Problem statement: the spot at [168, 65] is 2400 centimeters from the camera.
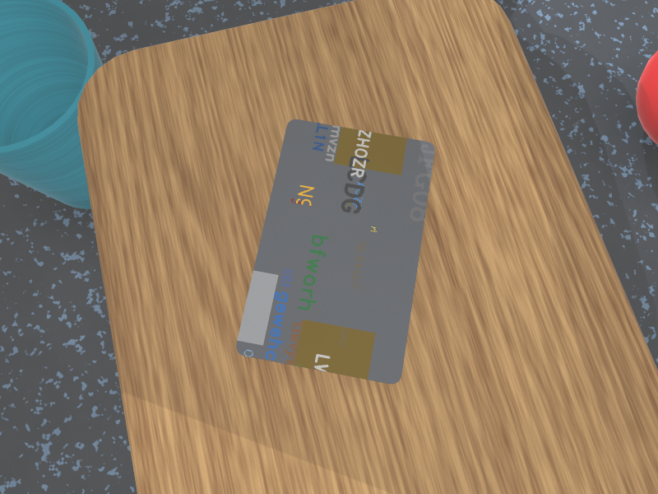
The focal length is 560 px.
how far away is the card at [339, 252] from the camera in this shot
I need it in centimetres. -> 18.8 centimeters
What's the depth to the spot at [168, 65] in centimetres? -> Roughly 20.9 centimeters. The 2400 centimeters figure must have the wrong number or unit.
